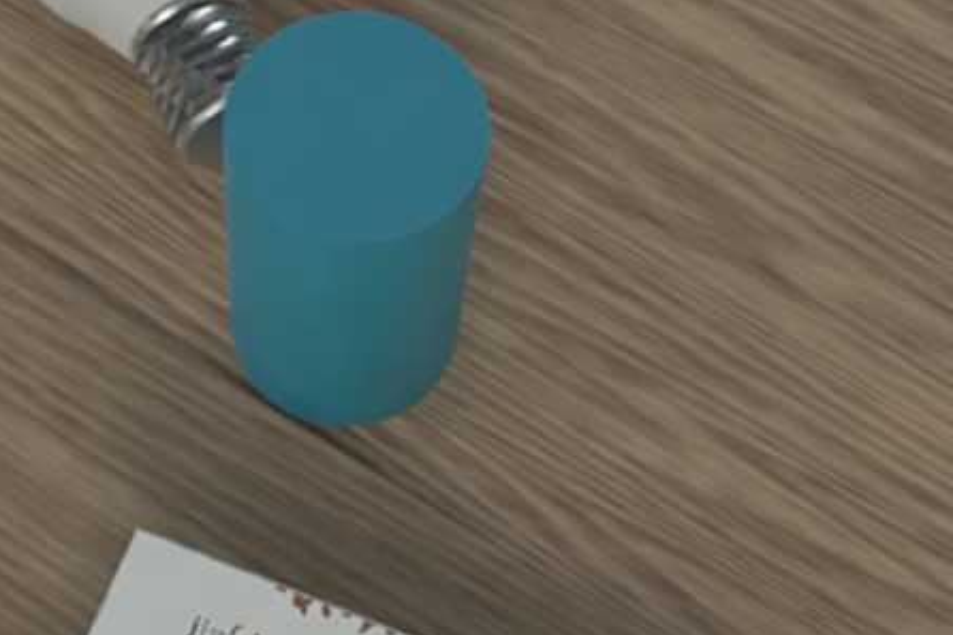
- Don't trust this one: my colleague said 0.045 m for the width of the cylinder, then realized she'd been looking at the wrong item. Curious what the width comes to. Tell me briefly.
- Maybe 0.044 m.
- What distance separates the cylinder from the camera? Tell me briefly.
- It's roughly 0.396 m from the lens.
